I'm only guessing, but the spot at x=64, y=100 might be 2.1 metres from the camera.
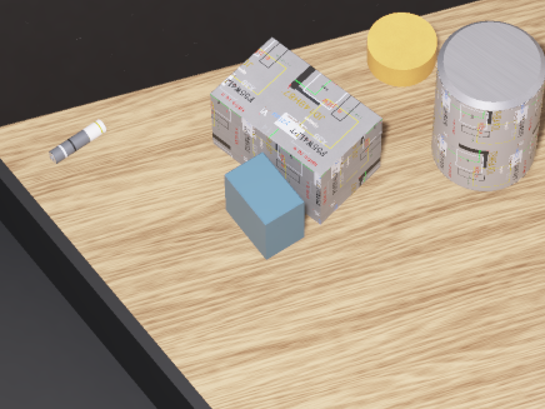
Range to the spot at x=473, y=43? about 1.79 metres
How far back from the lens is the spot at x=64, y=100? about 2.44 metres
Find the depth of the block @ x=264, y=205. about 1.8 metres
